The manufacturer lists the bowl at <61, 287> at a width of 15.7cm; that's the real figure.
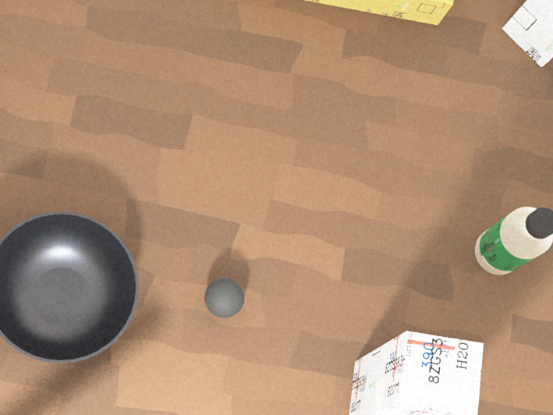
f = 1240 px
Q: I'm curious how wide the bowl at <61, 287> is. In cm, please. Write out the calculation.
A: True span = 15.7 cm, as given
So the width is 15.7 cm.
